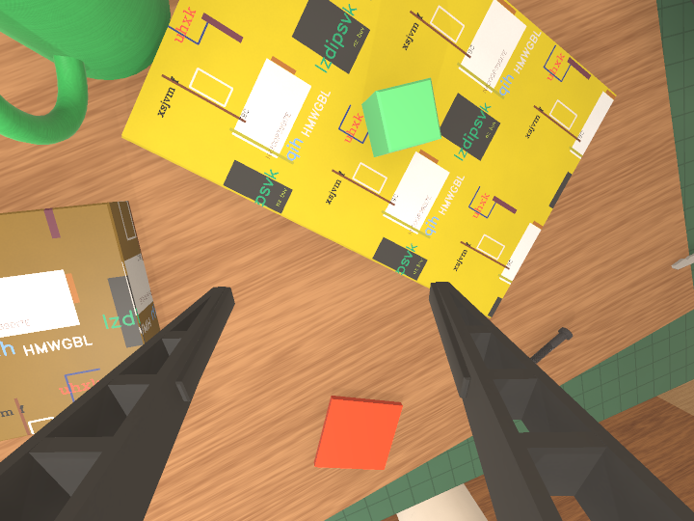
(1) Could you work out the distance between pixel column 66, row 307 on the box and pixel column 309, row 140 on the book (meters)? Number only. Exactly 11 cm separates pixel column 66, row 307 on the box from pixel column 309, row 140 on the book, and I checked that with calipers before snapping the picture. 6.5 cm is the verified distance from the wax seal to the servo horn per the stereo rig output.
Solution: 0.11
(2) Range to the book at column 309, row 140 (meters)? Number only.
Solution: 0.137
